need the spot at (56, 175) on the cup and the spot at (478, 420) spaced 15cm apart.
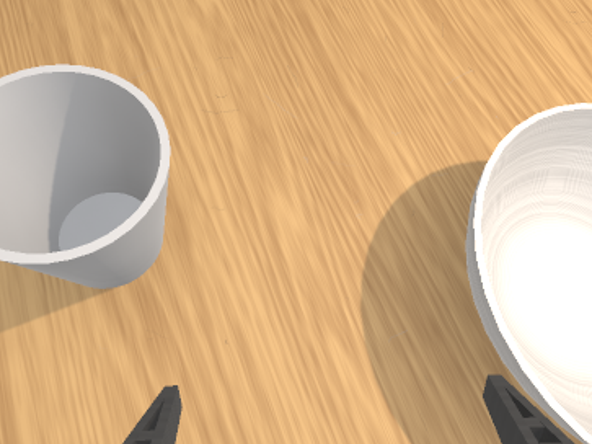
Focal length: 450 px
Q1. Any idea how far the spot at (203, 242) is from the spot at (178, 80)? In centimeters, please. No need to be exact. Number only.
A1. 10

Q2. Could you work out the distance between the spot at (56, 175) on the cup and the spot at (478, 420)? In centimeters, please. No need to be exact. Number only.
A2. 22

